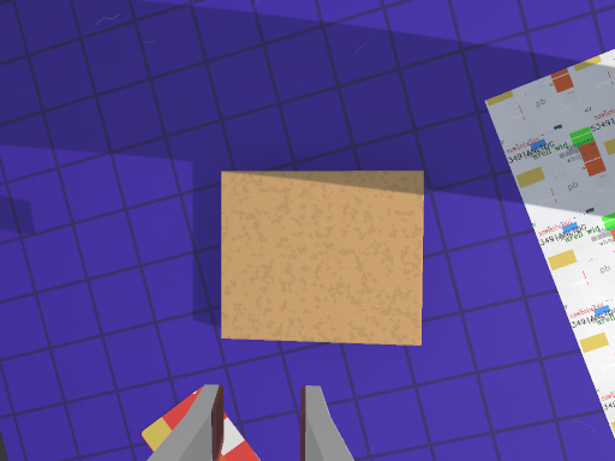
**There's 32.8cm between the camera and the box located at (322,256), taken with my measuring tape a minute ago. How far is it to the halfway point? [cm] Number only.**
16.4

